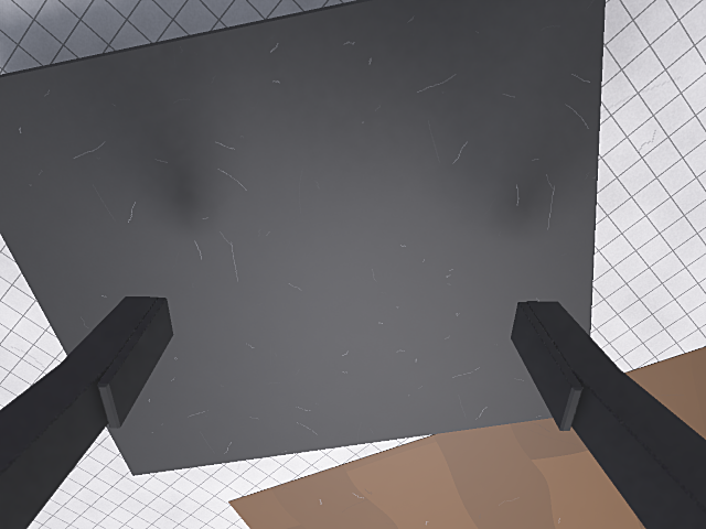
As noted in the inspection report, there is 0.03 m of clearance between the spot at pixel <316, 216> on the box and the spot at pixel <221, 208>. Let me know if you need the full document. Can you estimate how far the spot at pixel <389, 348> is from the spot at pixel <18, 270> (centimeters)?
15.9 centimeters
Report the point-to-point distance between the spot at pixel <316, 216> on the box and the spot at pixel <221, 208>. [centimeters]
3 centimeters, as you mentioned.
